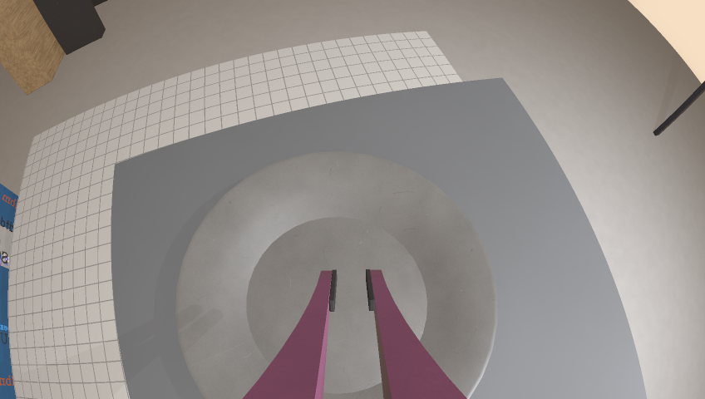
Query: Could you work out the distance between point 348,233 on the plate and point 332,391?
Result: Estimated: 11.1 cm.
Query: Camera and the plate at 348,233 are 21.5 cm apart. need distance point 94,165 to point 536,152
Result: Straight line: 42 cm.
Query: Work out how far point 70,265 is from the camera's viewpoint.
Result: It's 19 cm away.
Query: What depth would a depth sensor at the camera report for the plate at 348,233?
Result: The answer is 21.5 cm.
